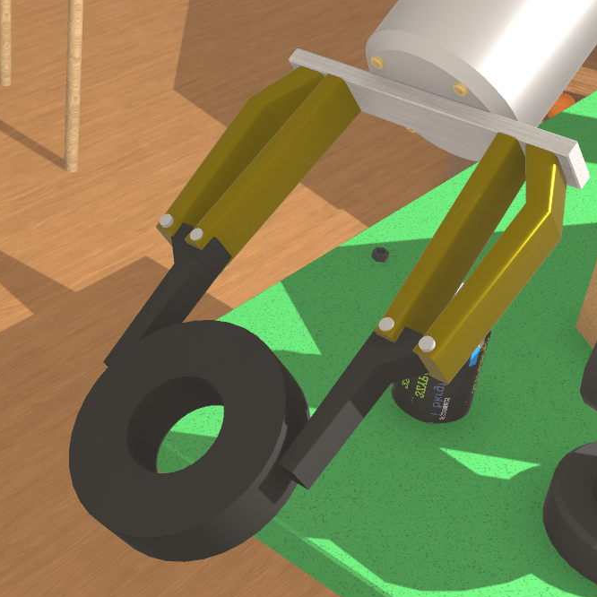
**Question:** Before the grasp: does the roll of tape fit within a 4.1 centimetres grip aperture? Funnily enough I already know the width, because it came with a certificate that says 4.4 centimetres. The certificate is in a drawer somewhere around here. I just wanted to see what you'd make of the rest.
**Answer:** No

